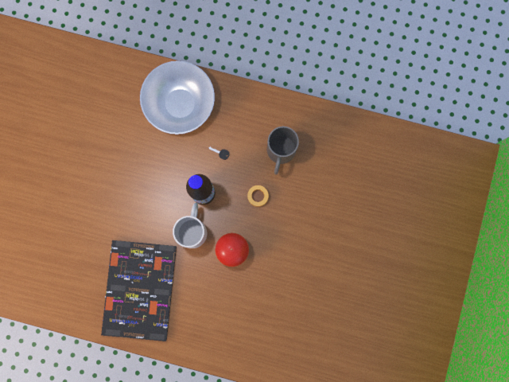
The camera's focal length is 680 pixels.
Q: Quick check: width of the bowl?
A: 0.18 meters
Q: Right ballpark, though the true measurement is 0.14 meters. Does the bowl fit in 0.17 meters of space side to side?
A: Yes
